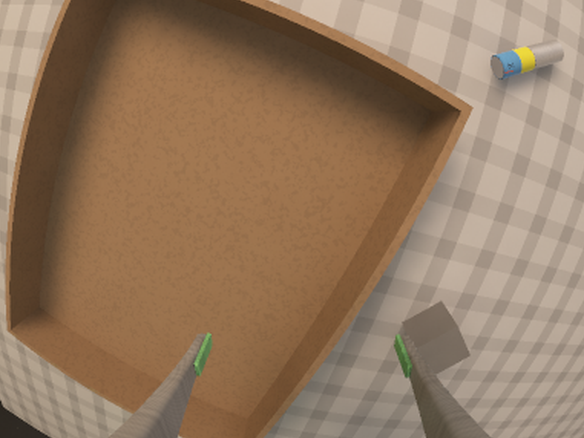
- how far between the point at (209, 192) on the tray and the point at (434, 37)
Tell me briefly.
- Close to 15.2 centimetres.
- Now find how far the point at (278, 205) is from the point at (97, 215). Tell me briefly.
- Around 11.8 centimetres, point to point.
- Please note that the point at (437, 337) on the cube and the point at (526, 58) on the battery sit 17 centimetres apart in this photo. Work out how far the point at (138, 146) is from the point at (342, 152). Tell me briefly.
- I get 11.8 centimetres.
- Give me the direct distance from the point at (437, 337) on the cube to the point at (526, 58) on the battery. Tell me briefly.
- 17 centimetres, as you mentioned.
